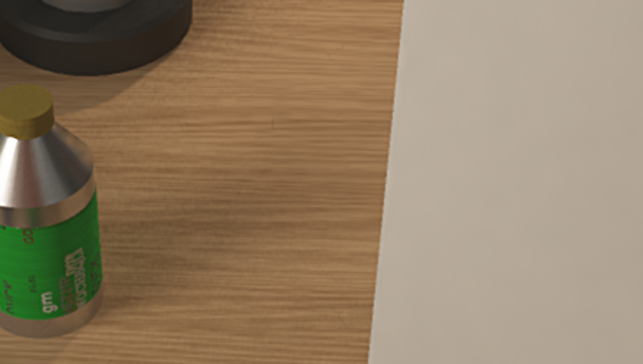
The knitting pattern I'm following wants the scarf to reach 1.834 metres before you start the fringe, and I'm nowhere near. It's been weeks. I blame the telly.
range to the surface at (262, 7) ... 1.062 metres
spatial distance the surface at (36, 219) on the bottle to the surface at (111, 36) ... 0.253 metres
